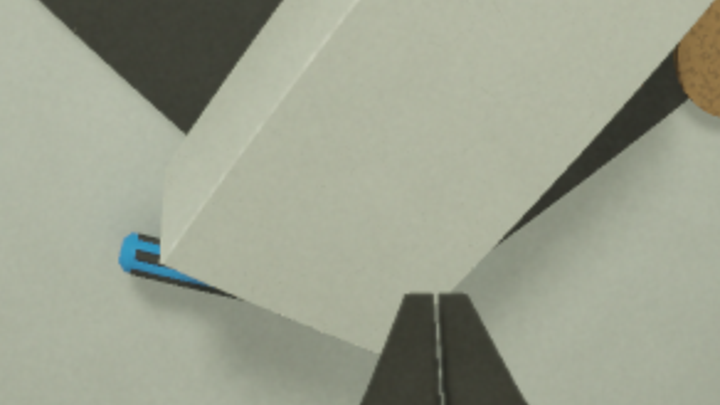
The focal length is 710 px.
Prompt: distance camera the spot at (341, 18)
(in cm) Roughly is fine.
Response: ~18 cm

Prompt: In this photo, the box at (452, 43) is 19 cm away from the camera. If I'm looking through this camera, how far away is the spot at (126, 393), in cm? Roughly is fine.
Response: ~33 cm

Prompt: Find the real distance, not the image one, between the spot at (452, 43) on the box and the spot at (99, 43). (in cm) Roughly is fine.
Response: ~12 cm

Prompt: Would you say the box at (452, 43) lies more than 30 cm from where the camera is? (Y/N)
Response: N

